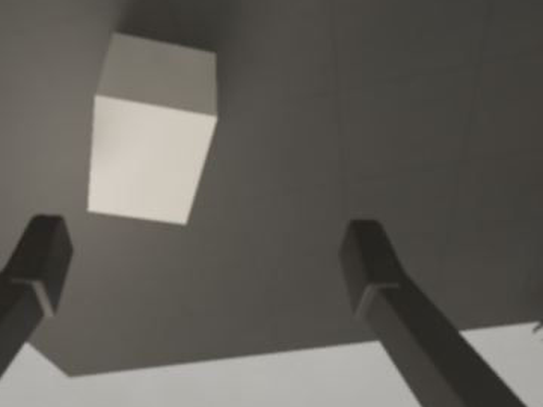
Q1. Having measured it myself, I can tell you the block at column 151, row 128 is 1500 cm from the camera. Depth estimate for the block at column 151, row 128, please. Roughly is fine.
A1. Roughly 14 cm. The 1500 cm figure must have the wrong number or unit.

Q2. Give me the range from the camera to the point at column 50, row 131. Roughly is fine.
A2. 18 cm from the camera.

